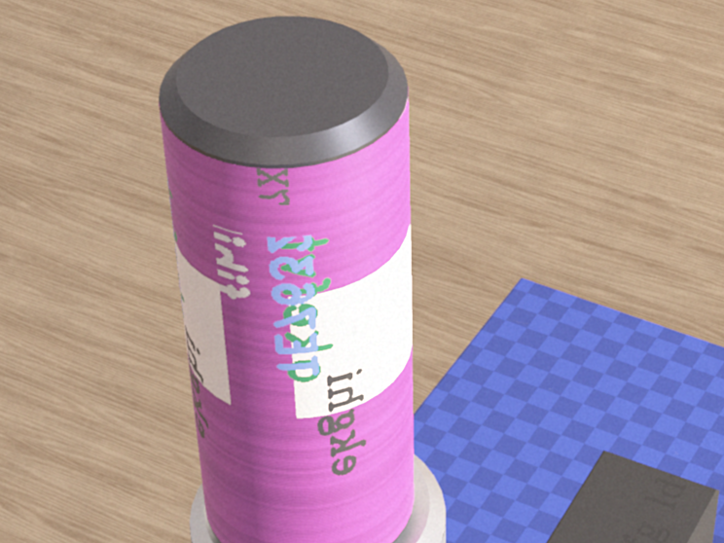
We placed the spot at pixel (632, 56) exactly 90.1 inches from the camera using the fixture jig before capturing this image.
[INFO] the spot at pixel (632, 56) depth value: 90.1 inches
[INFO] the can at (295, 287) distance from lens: 14.8 inches
